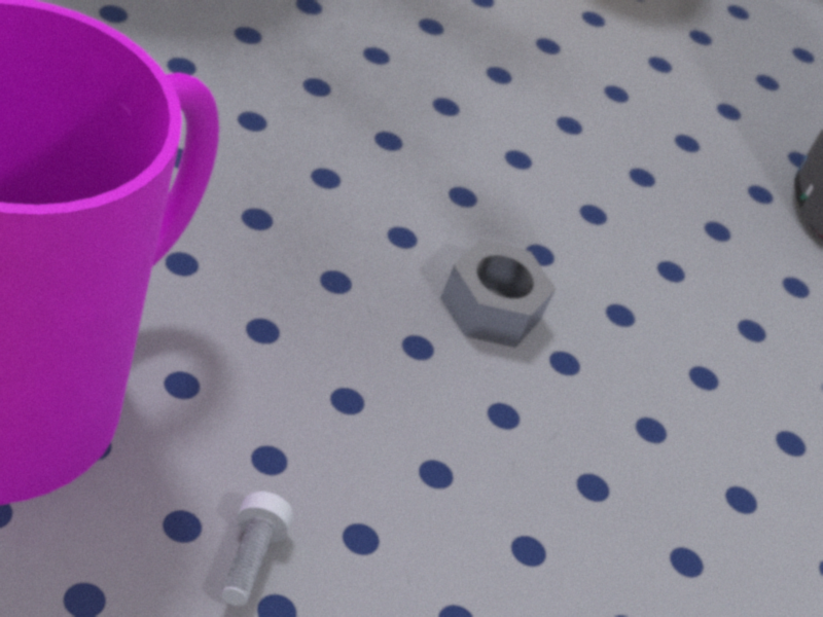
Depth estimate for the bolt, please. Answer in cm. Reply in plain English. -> Estimated at 43cm.
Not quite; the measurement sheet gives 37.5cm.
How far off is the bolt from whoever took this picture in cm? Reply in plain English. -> 37.5cm.
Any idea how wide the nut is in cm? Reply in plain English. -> 3.1cm
